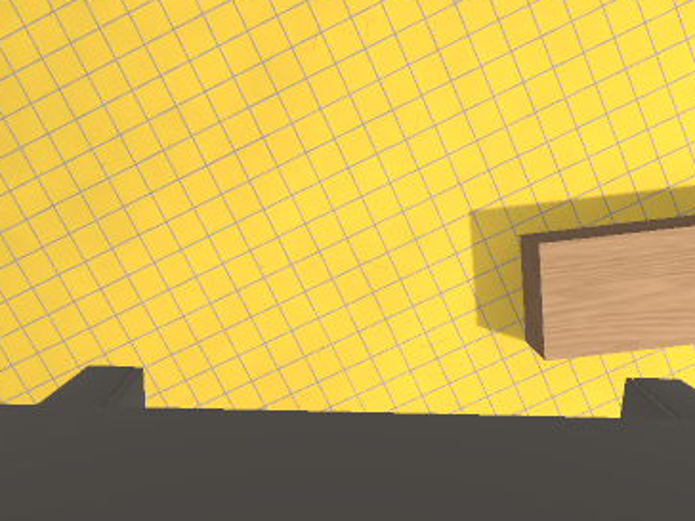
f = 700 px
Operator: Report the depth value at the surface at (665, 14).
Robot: approximately 31.2 cm
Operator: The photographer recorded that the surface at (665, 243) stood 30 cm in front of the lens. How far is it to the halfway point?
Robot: 15 cm
